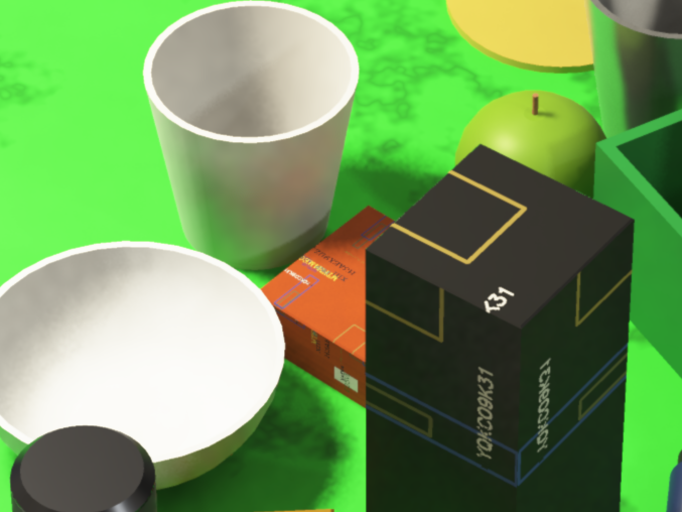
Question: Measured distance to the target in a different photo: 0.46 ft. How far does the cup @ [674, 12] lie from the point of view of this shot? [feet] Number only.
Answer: 6.7

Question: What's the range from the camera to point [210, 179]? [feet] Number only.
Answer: 6.4

